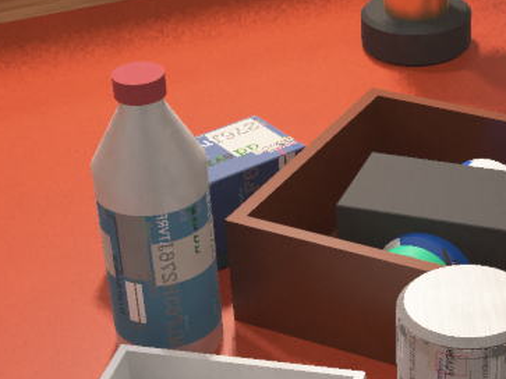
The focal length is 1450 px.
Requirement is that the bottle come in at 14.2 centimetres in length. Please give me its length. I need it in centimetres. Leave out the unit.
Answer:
17.5
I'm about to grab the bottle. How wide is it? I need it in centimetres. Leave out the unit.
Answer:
6.5
